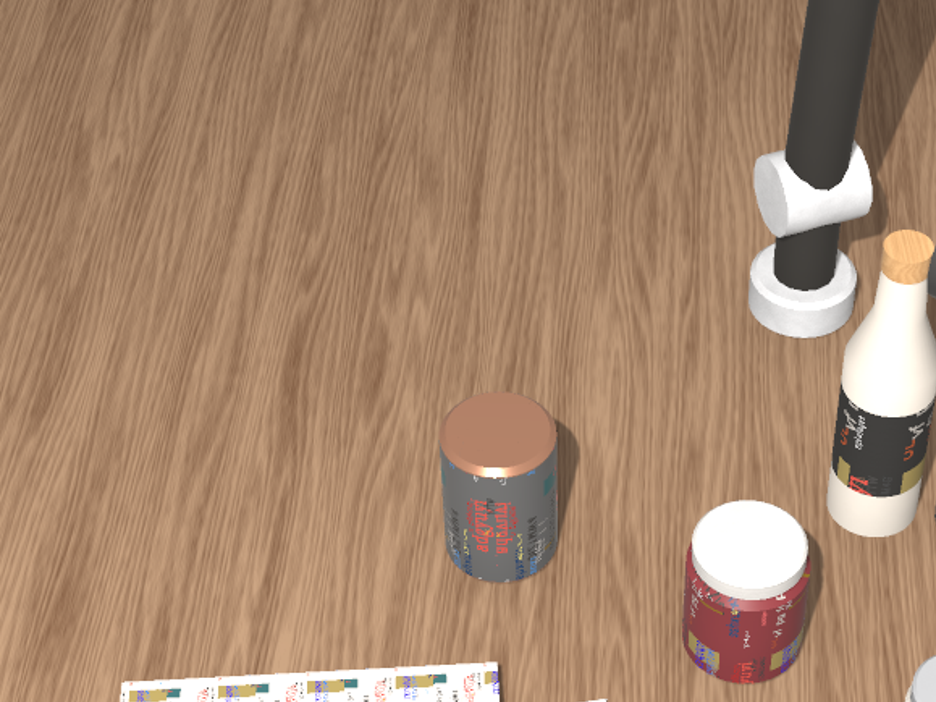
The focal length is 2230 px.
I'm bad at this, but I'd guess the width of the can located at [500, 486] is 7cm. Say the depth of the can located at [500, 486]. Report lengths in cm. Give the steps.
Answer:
Actual size ≈ 7.2 cm
Opposite edges: (442, 486), (556, 486)
Size in pixels = 556 - 442 = 114 px
Distance = focal length * actual size / size in pixels = 2230 * 7.2 / 114 = 140.8 cm
